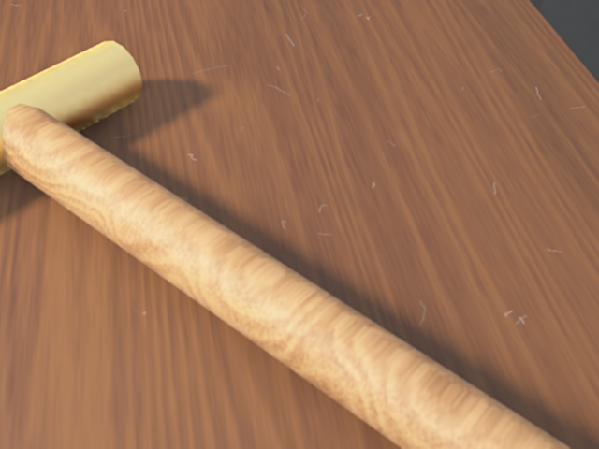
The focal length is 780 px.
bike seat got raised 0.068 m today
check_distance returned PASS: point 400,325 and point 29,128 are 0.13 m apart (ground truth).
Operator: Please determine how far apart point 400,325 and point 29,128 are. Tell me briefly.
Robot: No need to estimate: it's 0.13 m.
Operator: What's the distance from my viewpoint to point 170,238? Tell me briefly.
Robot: Depth: 0.215 m.
